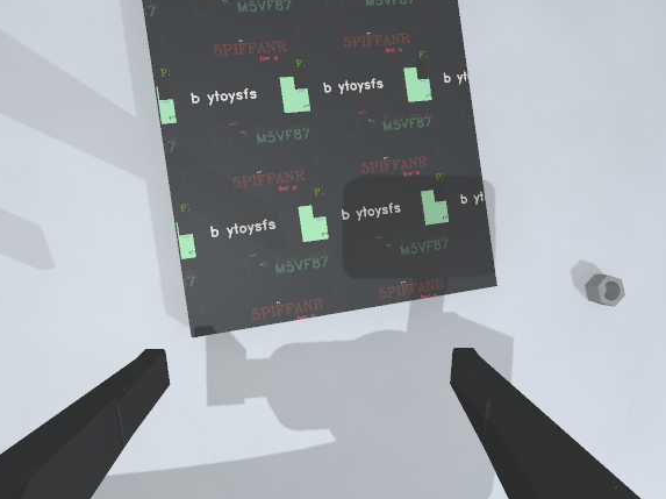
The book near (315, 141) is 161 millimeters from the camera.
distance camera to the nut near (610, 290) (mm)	192
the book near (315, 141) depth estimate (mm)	161
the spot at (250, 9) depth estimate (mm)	157
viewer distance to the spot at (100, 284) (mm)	156
